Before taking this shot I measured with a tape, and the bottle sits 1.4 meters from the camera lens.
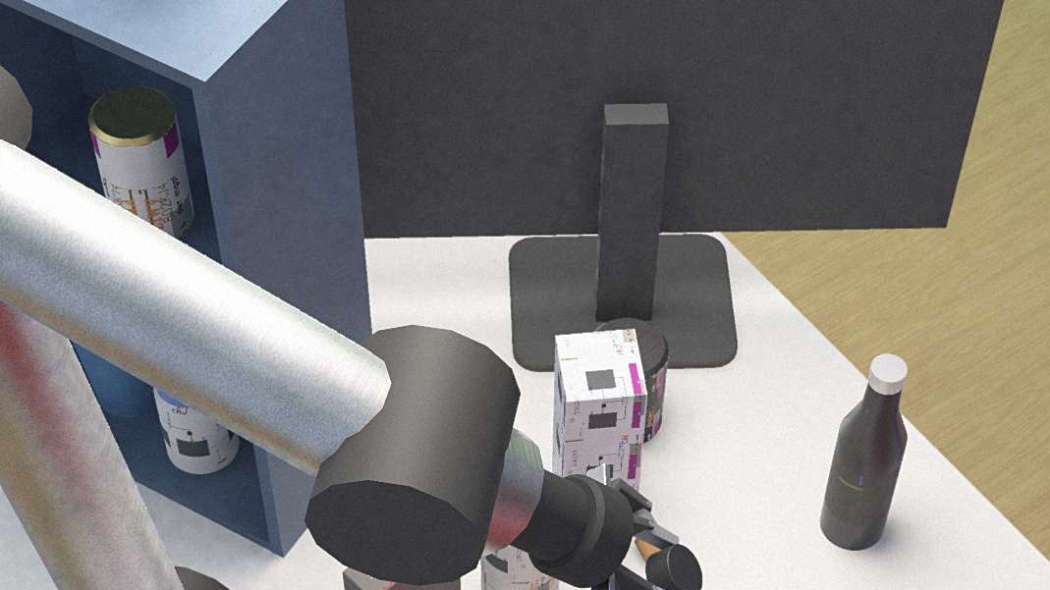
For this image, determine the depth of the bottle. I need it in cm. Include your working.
Distance from the camera ≈ 140.0 cm (given)
So the depth is 140.0 cm.
